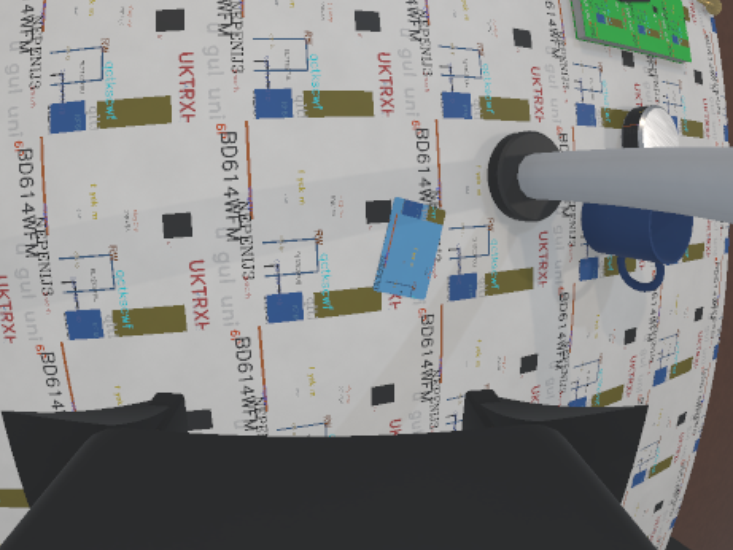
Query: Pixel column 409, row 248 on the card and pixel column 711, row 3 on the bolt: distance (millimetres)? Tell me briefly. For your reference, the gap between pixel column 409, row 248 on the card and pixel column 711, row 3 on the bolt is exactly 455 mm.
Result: According to the information above, 455 mm.
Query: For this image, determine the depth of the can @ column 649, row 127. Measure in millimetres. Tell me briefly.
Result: It's 353 mm away.
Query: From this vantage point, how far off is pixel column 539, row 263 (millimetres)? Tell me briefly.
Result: The depth is 361 mm.
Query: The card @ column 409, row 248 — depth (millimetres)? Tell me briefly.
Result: 321 mm from the camera.
